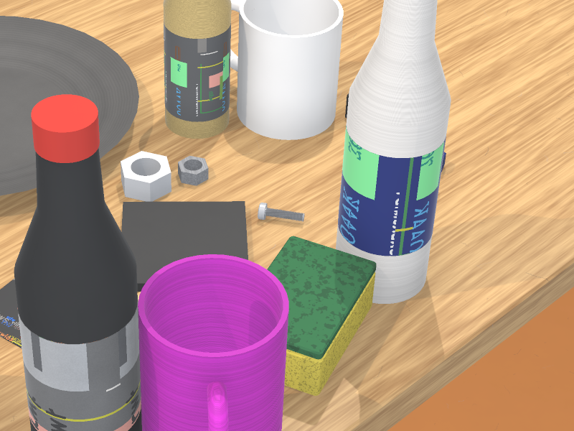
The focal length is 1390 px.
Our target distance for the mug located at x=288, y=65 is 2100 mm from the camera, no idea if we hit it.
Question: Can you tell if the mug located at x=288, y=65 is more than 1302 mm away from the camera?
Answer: no

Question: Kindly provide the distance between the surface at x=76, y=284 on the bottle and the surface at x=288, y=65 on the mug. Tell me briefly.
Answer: Roughly 356 mm in a straight line.

